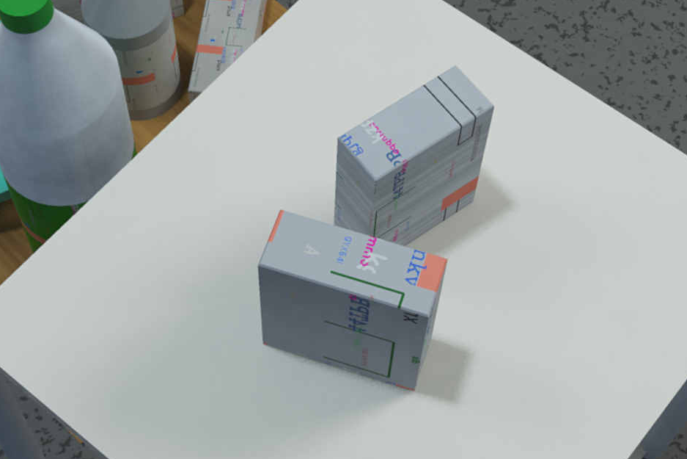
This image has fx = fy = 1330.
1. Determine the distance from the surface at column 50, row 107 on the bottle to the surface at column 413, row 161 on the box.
27.6 centimeters.
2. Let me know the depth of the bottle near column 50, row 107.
76.1 centimeters.
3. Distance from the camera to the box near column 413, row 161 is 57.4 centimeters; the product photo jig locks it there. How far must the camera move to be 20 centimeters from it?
37.4 centimeters.
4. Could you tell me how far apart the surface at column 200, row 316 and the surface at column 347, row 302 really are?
10.1 centimeters.
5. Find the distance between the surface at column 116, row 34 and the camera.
96 centimeters.
